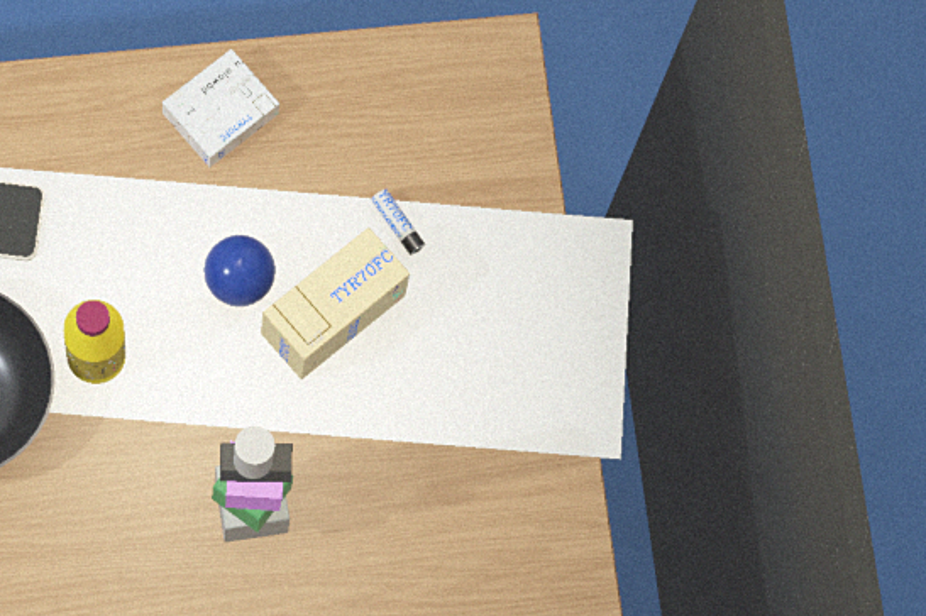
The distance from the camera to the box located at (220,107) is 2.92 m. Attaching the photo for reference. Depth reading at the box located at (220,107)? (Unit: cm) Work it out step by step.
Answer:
Depth ≈ 292.0 cm, as given
No estimate is needed, so the answer is 292.0 cm.
